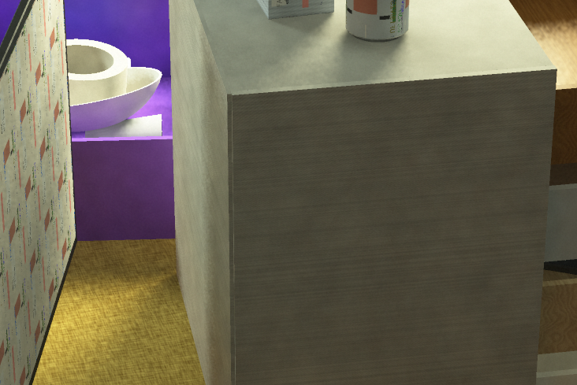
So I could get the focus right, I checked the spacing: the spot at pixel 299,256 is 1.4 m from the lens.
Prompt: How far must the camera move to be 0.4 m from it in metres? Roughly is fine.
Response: 1 m

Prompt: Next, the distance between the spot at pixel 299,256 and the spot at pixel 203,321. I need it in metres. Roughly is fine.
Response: 0.2 m

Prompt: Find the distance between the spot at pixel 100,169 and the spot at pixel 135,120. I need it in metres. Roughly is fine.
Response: 0.1 m

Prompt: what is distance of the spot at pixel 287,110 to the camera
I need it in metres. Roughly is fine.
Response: 1.3 m

